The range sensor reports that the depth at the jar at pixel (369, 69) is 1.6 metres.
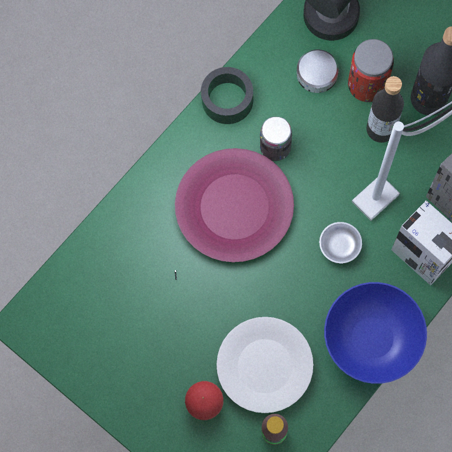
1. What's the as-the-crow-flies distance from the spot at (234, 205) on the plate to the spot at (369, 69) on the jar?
0.27 metres
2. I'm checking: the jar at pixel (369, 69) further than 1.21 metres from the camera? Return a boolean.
true
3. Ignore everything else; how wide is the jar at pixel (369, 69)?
0.06 metres wide.
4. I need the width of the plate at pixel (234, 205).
0.17 metres
